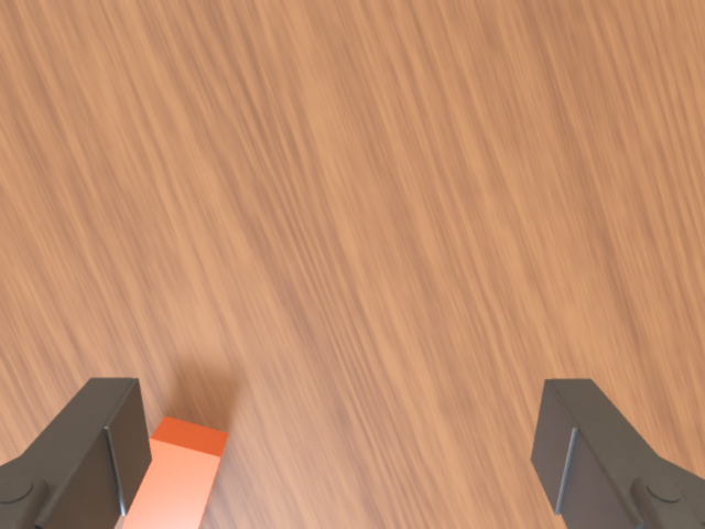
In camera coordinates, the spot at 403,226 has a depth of 24.4 cm.
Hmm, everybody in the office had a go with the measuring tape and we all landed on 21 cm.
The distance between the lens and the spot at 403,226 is 21 cm.
